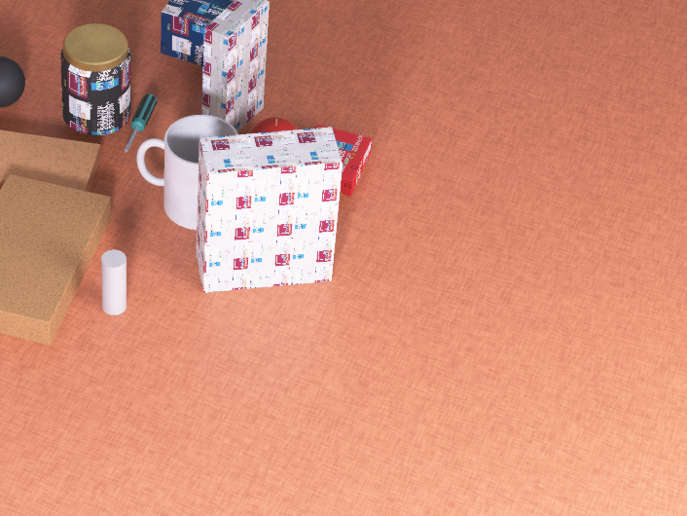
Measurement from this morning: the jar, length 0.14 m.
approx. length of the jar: 0.14 m.
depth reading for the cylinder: 2.31 m.
